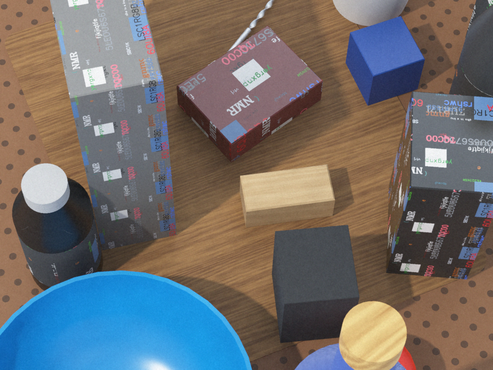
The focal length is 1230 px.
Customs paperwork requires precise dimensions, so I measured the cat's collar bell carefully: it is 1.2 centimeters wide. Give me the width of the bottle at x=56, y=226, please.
5.2 centimeters.

